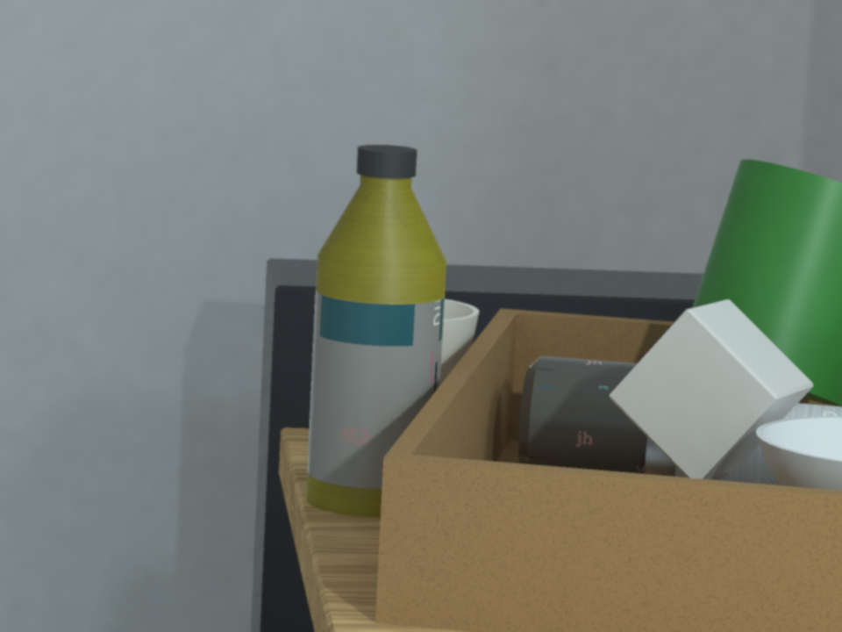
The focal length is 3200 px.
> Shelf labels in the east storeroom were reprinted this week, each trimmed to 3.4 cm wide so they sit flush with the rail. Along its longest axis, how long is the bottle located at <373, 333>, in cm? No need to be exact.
approximately 19 cm
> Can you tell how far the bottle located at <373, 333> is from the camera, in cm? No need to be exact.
approximately 159 cm
